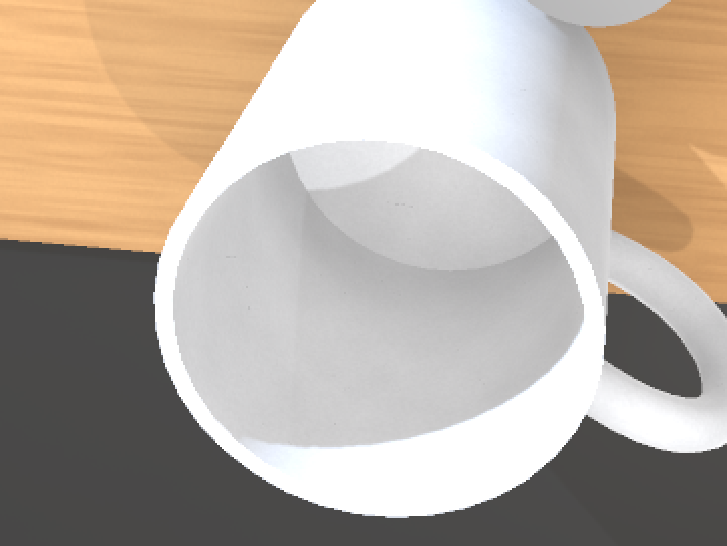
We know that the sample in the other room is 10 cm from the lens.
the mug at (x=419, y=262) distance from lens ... 34 cm
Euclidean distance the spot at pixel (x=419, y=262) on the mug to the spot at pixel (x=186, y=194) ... 5 cm
